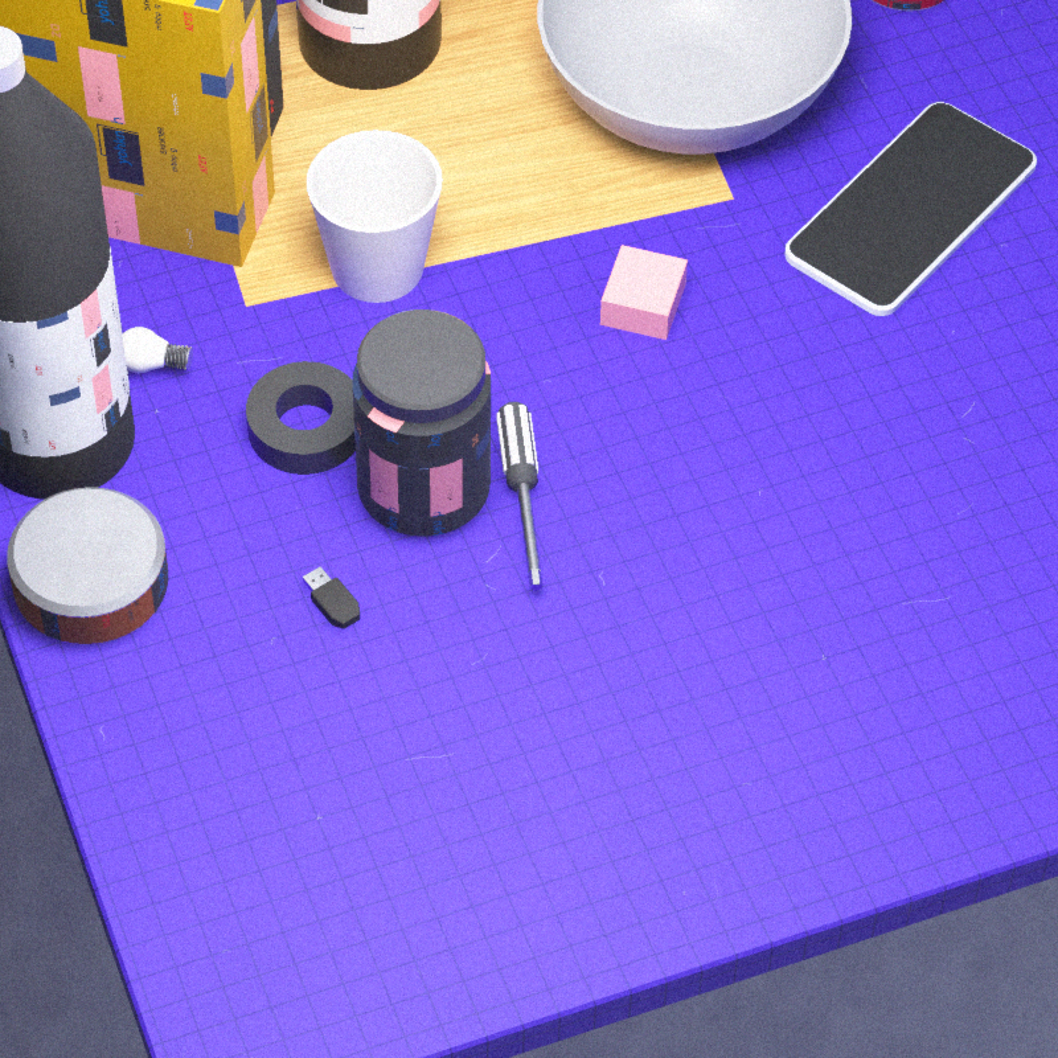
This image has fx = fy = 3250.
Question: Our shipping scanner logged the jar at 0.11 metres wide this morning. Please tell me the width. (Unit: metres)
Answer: 0.11

